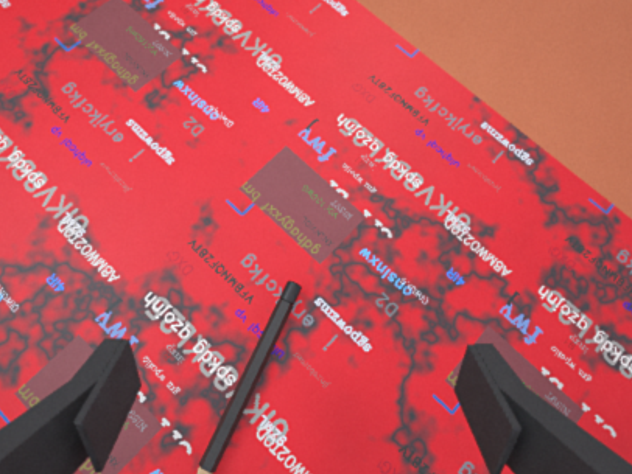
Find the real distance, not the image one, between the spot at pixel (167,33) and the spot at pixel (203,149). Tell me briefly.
Around 10.1 centimeters, point to point.
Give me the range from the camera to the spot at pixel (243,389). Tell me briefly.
That's 21.3 centimeters.
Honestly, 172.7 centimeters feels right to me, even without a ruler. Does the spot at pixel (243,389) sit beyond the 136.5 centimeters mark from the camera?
No.
